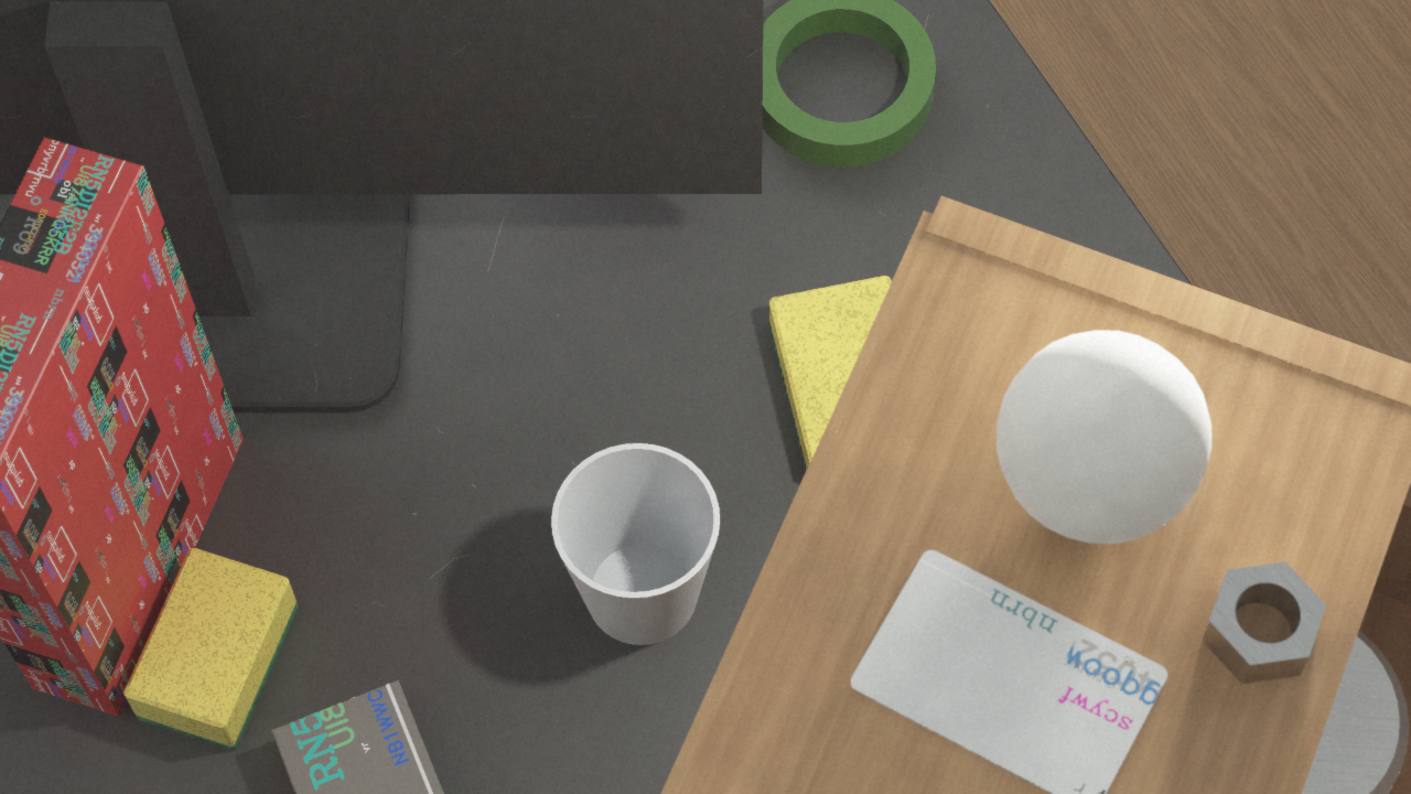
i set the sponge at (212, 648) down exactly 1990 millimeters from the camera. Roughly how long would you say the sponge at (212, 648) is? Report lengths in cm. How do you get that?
Distance from the camera ≈ 199.0 cm (given)
Edges: (175, 731), (247, 564)
Size in pixels = √((247 - 175)² + (731 - 564)²) = 182 px
Focal length ≈ 2890 px
Actual size = distance from the camera × size in pixels / focal length = 199.0 × 182 / 2890 = 12.5 cm
